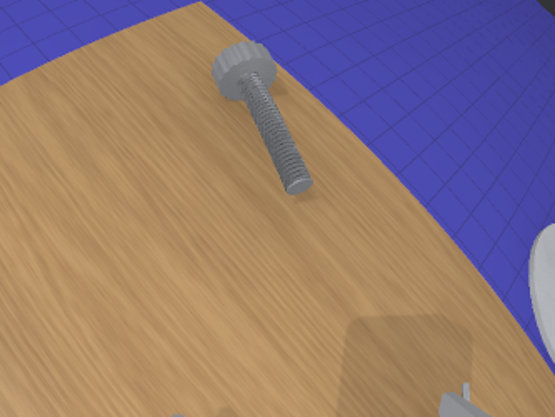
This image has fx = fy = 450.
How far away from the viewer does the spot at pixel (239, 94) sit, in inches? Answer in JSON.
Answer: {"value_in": 8.2}
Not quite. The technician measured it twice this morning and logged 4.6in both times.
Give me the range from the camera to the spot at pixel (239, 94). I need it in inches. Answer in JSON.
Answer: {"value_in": 4.6}
